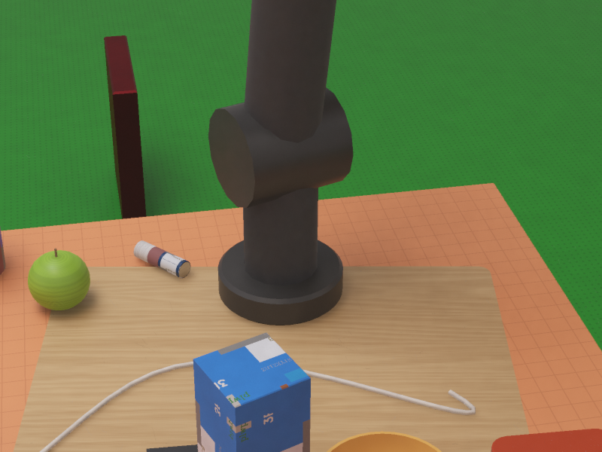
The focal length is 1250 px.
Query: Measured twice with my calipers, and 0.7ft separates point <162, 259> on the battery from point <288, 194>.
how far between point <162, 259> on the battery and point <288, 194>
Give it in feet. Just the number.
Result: 0.7
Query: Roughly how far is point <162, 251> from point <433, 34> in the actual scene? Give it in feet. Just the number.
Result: 8
